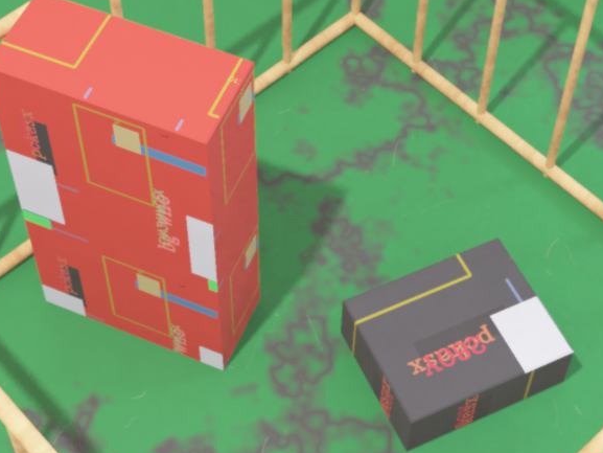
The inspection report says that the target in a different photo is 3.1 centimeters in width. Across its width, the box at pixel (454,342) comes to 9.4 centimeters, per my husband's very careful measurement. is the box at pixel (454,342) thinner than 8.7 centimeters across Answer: no
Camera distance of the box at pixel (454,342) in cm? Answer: The camera is 68.4 centimeters from the box at pixel (454,342).
